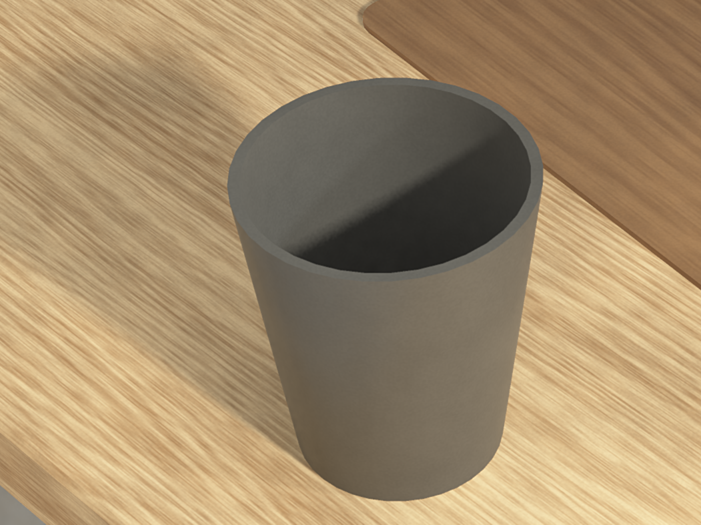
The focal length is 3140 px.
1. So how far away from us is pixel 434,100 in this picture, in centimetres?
79.9
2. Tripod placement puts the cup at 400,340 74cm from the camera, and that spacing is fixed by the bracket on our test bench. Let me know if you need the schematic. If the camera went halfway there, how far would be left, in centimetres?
37
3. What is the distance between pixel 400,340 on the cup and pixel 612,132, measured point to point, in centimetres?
17.1
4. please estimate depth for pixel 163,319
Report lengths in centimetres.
84.4
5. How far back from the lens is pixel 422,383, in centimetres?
75.3
